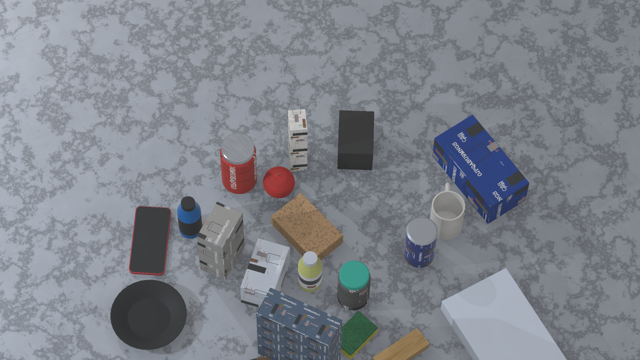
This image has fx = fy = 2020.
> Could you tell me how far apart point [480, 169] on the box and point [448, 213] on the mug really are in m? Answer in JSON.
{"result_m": 0.12}
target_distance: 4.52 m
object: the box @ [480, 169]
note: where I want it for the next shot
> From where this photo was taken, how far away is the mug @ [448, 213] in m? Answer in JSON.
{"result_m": 4.37}
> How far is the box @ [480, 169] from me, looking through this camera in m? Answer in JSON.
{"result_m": 4.33}
